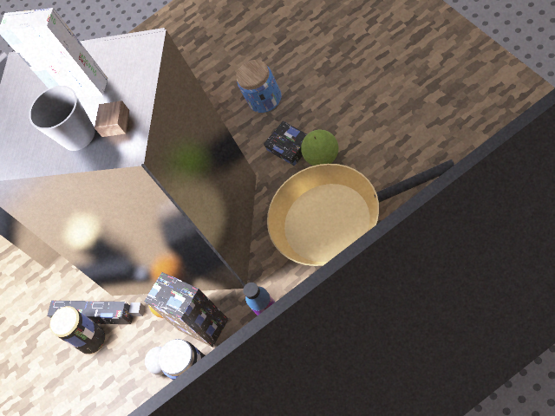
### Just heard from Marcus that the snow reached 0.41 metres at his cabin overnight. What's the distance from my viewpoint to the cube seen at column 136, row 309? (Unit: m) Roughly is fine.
Close to 1.7 metres.

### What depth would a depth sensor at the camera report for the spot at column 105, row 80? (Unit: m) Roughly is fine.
The spot at column 105, row 80 sits about 1.3 metres away.

